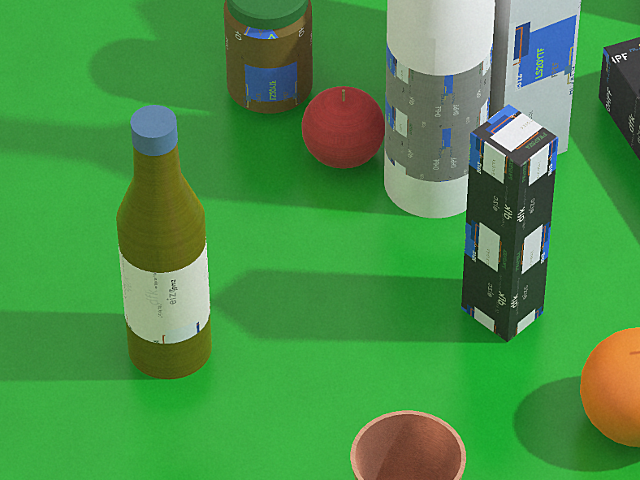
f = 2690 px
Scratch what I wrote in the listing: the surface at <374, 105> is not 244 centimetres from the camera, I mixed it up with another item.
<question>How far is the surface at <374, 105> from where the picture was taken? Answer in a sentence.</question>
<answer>That's 202 centimetres.</answer>
